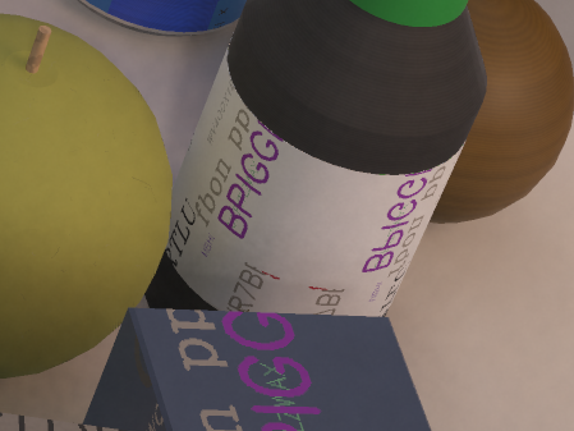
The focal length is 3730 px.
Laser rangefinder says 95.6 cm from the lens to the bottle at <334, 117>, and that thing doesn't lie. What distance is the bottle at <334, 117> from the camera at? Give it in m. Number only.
0.956
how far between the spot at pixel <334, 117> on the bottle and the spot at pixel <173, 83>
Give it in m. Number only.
0.153
